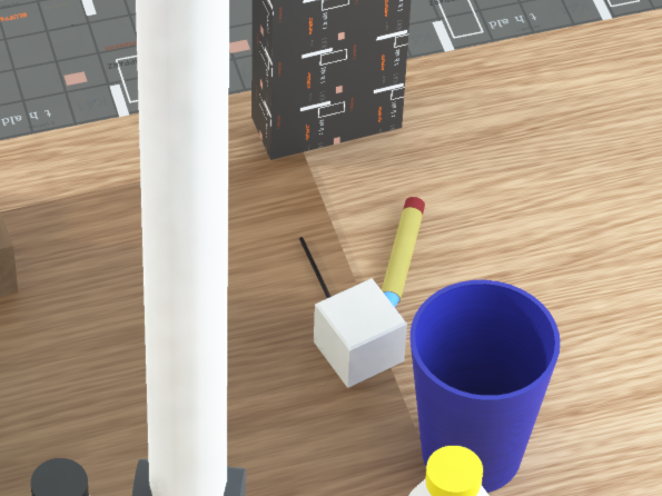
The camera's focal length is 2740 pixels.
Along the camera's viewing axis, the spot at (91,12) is 2968 millimeters out.
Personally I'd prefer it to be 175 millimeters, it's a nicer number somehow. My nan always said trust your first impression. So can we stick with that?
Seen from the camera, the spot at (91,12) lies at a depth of 2968 millimeters.
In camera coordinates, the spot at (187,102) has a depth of 1193 millimeters.
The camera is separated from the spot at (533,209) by 1775 millimeters.
